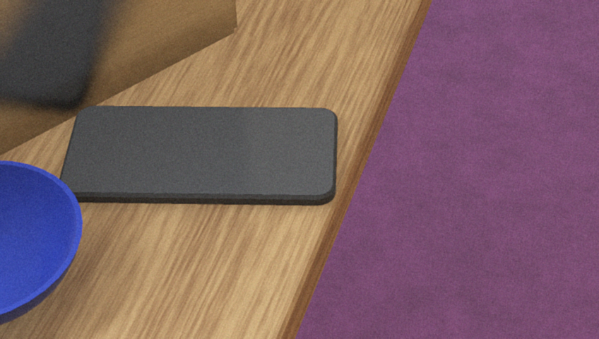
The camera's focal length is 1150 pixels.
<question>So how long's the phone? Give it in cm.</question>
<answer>15.8 cm</answer>
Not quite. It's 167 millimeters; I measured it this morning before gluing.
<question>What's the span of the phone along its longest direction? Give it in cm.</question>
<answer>16.7 cm</answer>
